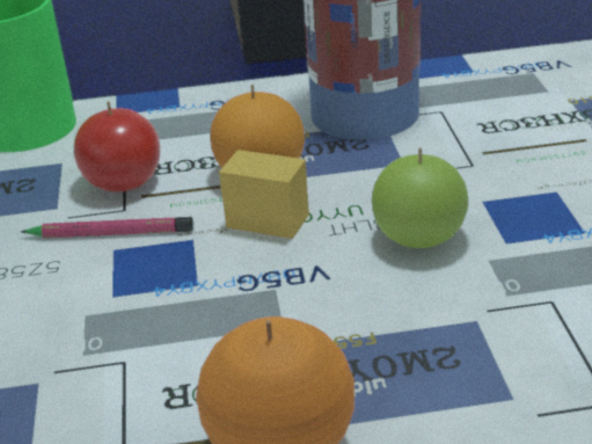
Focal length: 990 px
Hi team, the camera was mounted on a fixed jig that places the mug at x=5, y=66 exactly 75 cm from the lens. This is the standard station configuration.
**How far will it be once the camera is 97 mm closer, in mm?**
653 mm

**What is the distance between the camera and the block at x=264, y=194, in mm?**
approx. 651 mm

